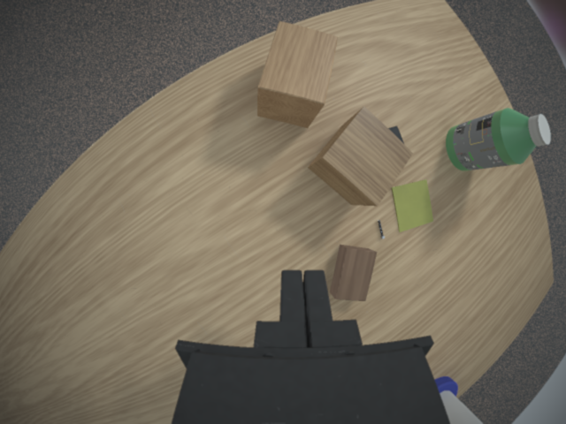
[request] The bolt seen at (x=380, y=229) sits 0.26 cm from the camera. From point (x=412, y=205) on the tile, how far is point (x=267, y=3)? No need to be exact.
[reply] 1.47 m
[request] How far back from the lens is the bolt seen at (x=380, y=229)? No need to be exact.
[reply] It looks closer to 0.26 m, so I'd double-check that 0.26 cm.
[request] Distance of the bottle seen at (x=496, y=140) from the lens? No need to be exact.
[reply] 0.18 m
